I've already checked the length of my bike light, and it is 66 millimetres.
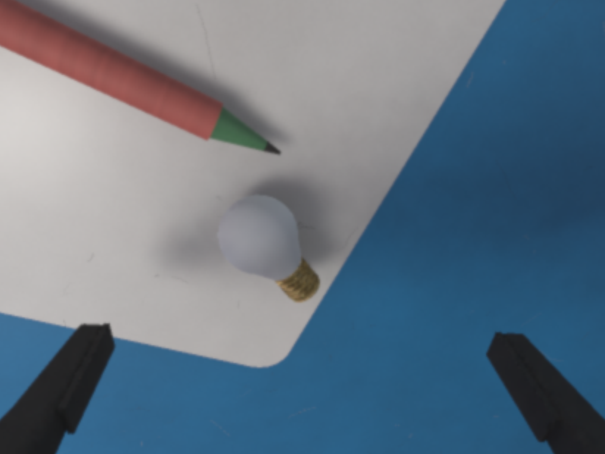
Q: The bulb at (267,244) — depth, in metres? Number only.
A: 0.101
